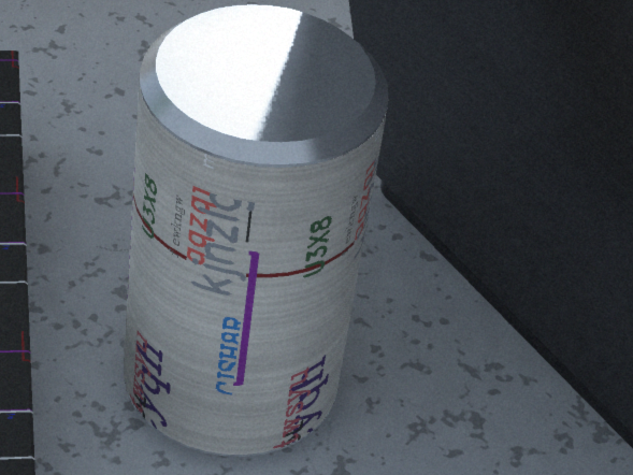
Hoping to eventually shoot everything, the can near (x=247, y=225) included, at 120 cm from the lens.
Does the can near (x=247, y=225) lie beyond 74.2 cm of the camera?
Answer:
Nope.
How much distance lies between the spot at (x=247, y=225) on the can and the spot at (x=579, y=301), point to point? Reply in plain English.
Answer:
~11.7 cm
